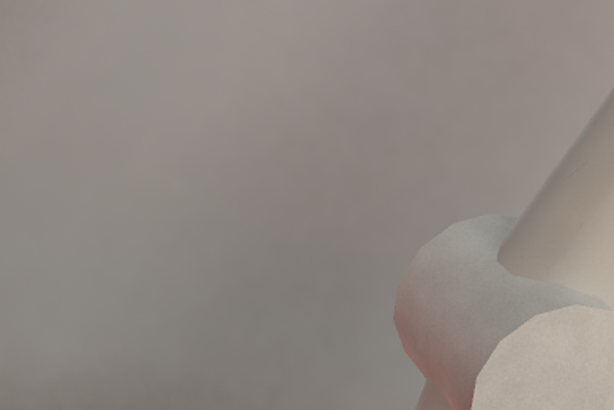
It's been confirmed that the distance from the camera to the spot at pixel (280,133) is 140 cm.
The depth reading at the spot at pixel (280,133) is 140 cm.
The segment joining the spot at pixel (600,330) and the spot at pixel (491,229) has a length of 7 cm.
